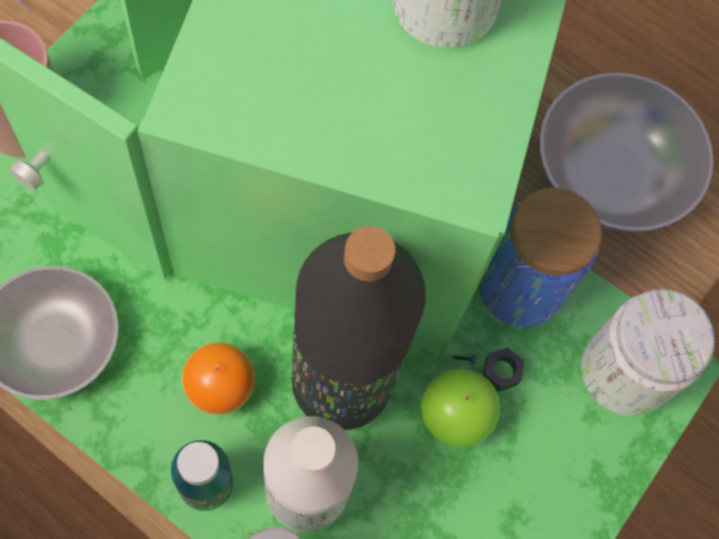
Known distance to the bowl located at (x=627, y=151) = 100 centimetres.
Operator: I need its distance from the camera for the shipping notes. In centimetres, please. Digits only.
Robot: 100
